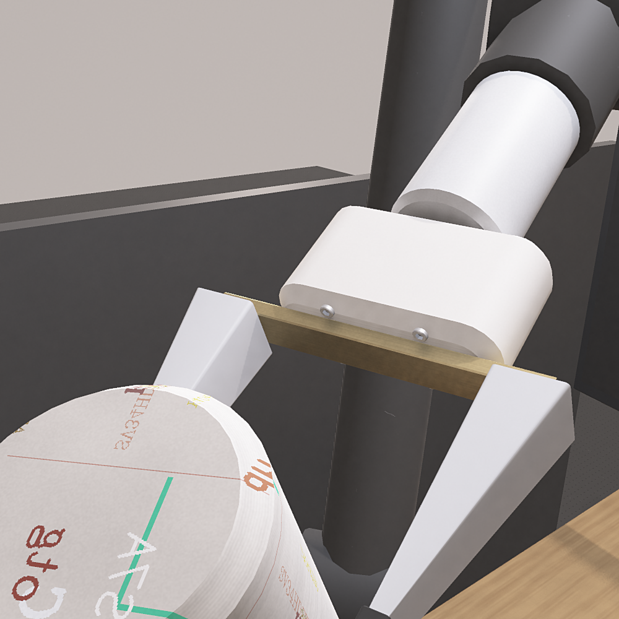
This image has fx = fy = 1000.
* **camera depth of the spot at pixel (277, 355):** 101 centimeters
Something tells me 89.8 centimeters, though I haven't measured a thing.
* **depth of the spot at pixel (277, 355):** 101 centimeters
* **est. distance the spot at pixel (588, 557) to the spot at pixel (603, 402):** 15.6 centimeters
